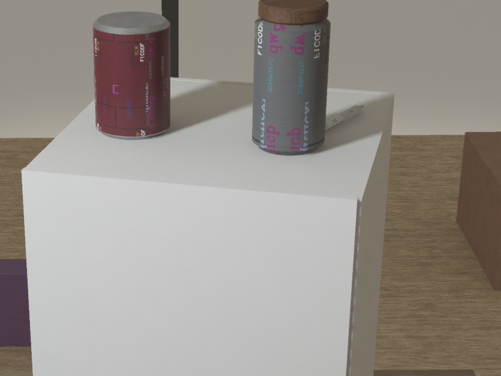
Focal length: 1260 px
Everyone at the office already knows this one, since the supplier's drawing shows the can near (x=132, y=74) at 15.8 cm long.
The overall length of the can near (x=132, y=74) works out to 15.8 cm.
